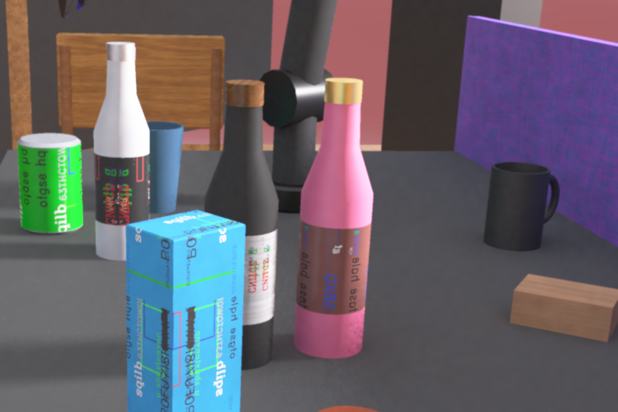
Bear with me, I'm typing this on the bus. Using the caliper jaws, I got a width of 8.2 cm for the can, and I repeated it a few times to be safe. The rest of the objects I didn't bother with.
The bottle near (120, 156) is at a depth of 118.8 cm.
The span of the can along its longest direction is 13.5 cm.
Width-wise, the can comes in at 8.2 cm.
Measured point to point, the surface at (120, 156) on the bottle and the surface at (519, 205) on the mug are 52.8 cm apart.
